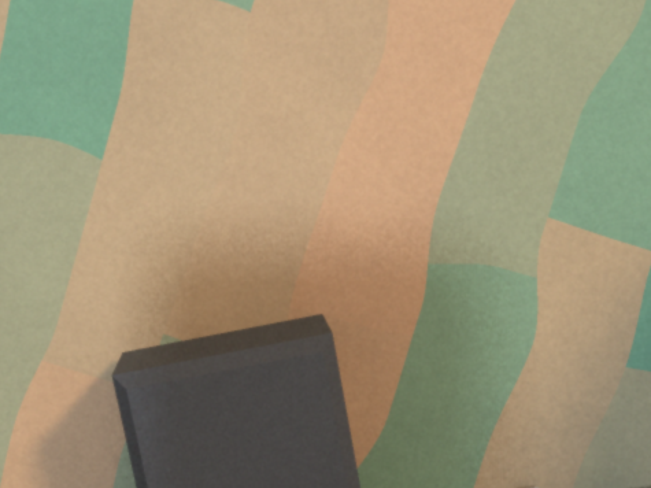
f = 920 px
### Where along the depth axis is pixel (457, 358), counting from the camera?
11.4cm

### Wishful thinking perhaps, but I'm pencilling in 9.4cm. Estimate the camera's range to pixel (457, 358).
11.4cm

